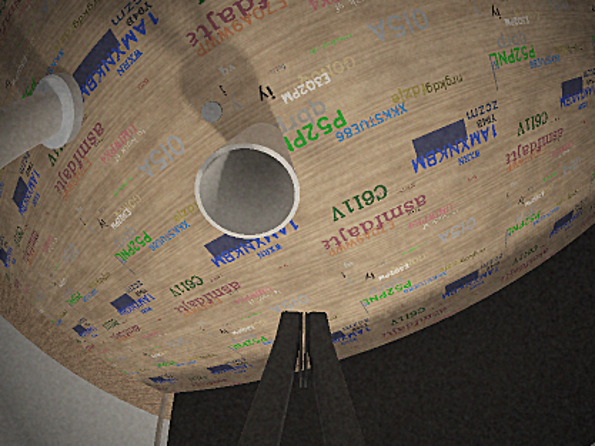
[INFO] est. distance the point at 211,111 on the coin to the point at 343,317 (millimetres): 358
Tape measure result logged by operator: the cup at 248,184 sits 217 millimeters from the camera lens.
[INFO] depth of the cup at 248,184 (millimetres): 217
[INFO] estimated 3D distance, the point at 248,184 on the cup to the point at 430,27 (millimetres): 234
